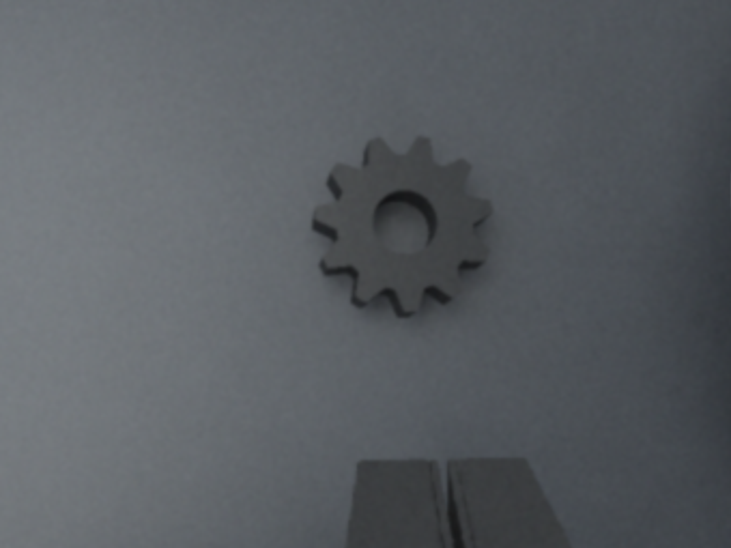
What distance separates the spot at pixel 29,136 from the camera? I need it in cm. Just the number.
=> 18
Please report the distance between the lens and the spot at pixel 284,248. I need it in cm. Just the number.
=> 18.1
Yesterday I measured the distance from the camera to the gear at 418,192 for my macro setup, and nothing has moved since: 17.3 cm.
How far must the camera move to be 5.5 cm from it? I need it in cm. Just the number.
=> 11.8
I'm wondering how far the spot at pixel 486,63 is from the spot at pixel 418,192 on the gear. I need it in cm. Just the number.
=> 2.8
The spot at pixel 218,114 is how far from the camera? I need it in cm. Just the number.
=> 18.1
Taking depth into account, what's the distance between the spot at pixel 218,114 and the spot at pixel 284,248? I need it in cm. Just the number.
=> 2.4
